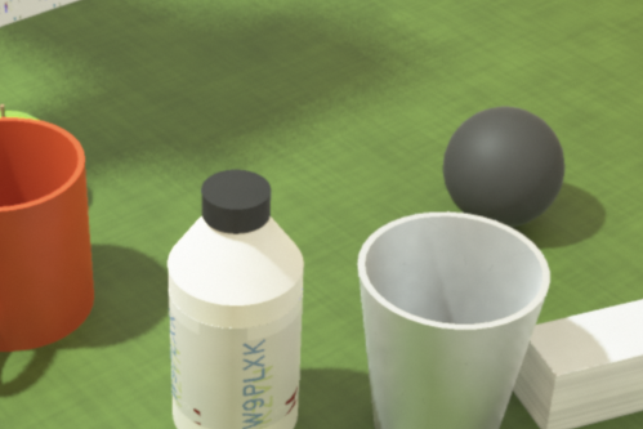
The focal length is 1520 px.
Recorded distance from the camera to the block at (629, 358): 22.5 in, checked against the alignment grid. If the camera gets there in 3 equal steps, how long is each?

Going by the figure you gave, it's 7.5 in.

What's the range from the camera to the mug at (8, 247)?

22.7 in from the camera.

